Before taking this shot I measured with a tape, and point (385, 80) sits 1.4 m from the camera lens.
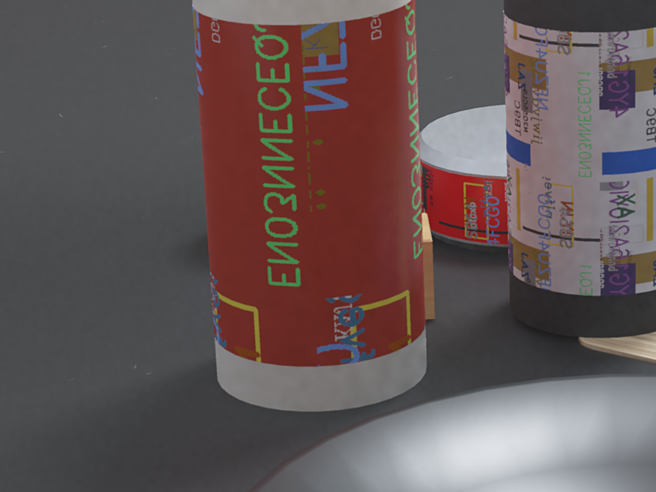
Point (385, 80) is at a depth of 1.4 m.
